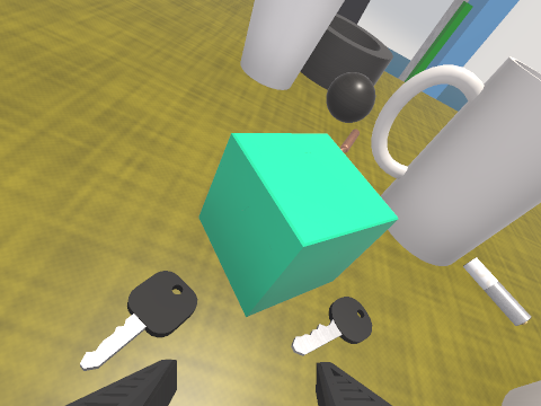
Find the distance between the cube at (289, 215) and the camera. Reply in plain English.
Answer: 0.099 m or so.
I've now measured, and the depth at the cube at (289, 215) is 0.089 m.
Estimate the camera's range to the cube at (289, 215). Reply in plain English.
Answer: That's 0.089 m.
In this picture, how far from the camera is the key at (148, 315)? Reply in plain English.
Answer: That's 0.099 m.
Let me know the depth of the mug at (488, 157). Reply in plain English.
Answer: It's 0.14 m away.
